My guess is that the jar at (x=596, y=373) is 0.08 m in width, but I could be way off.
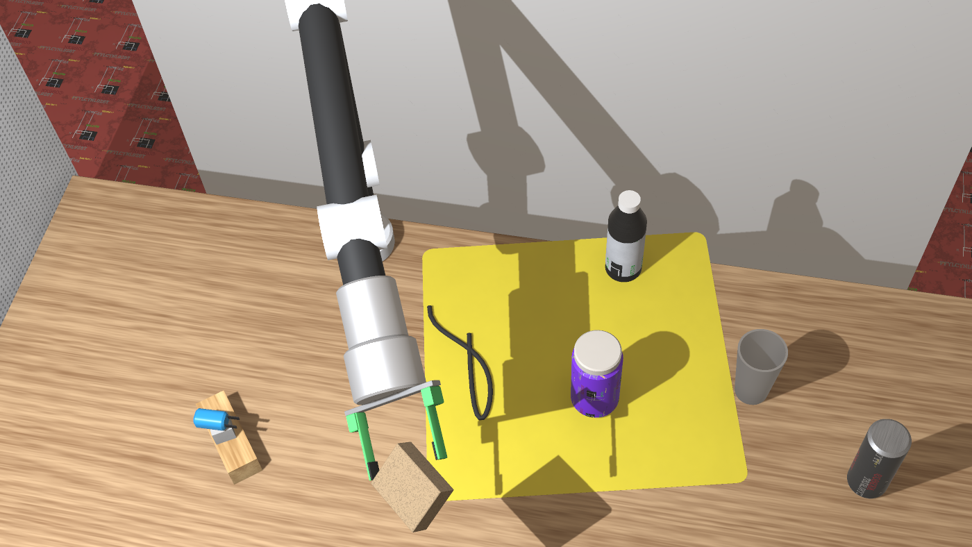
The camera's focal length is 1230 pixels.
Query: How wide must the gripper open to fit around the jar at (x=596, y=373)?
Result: My estimate is 0.06 m.
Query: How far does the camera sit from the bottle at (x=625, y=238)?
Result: Approximately 1.72 m.
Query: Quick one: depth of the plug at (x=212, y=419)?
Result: Its depth is about 1.62 m.
